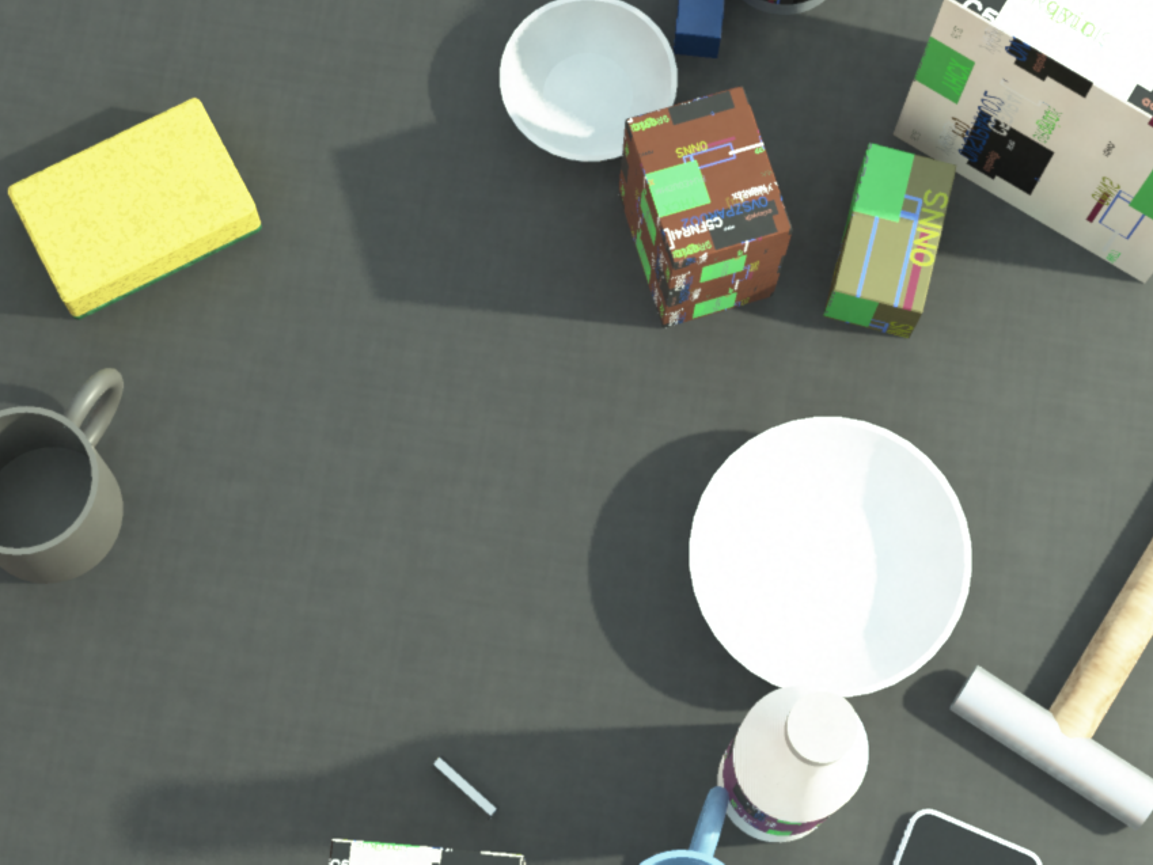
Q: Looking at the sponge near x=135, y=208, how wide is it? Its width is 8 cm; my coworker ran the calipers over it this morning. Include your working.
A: Physical size = 8.0 cm (given)
So the width is 8.0 cm.
